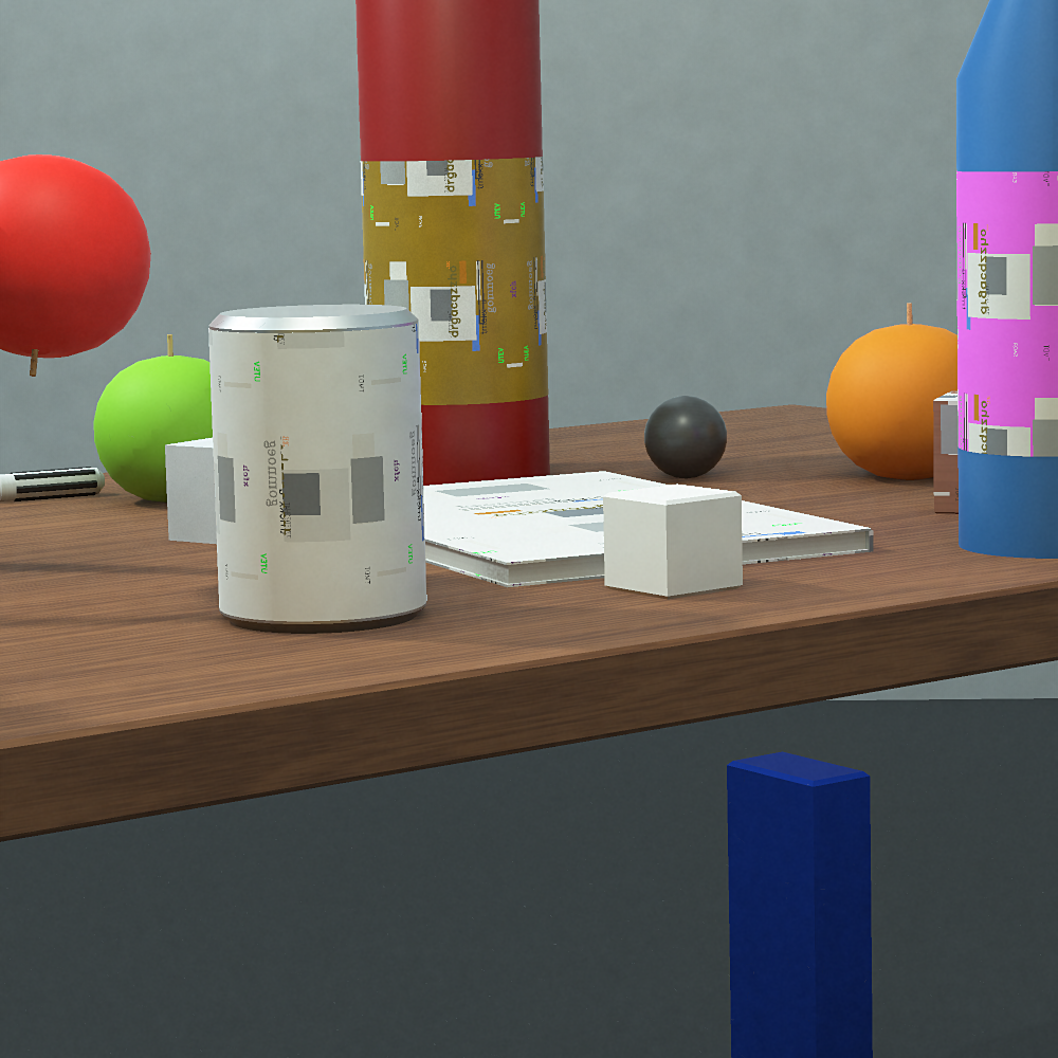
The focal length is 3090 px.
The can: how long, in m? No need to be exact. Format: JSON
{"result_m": 0.12}
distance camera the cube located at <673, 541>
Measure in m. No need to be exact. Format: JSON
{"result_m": 1.13}
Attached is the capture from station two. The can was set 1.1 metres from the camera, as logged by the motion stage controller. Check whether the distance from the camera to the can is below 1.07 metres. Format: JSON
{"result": false}
